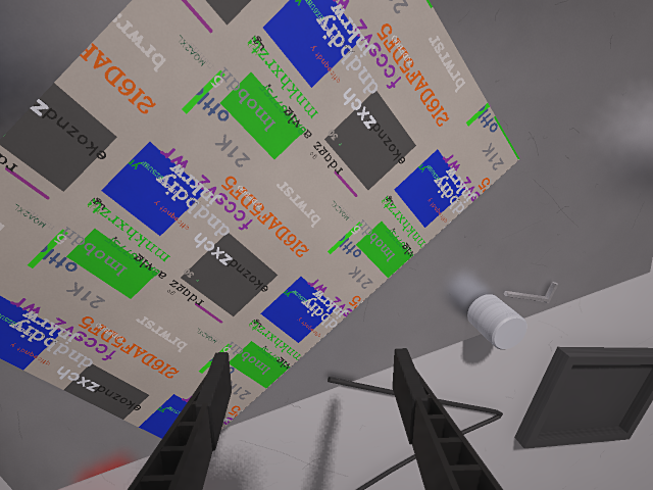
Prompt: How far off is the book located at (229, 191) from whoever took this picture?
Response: Roughly 6.8 in.

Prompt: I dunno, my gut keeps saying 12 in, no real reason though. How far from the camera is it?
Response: Roughly 6.8 in.

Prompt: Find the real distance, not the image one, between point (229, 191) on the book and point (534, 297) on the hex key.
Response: Roughly 8.2 in.

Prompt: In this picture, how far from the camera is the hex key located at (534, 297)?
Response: Roughly 10.5 in.

